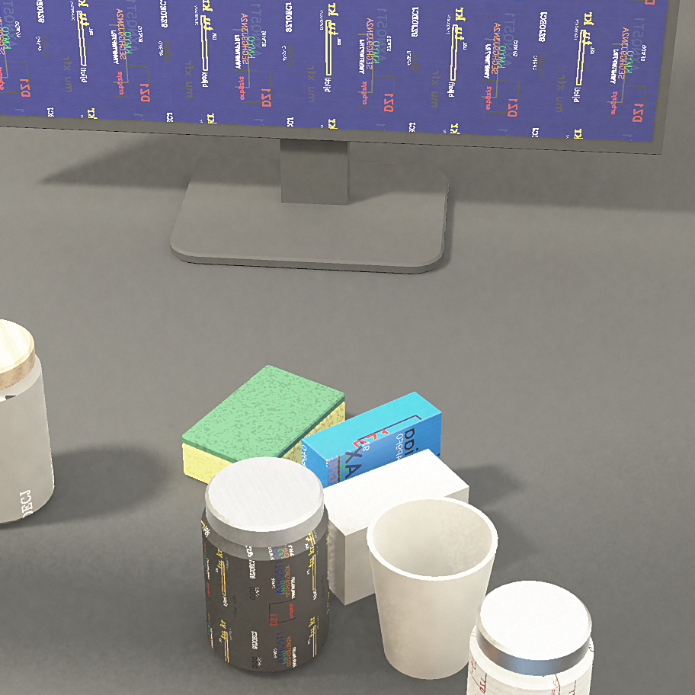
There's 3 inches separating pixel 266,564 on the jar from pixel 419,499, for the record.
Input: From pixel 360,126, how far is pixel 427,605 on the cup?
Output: About 15.5 inches
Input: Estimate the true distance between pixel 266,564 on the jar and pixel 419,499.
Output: 3 inches
